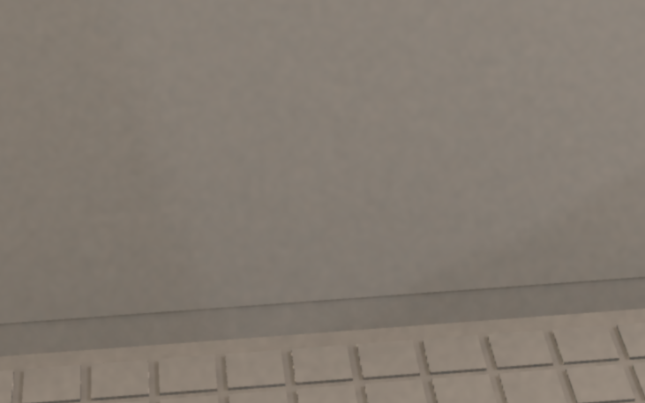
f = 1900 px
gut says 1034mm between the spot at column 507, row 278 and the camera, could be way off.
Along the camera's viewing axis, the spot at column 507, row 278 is 558mm out.
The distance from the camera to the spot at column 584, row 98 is 556mm.
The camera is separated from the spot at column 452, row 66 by 552mm.
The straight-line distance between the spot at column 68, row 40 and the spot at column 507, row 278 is 145mm.
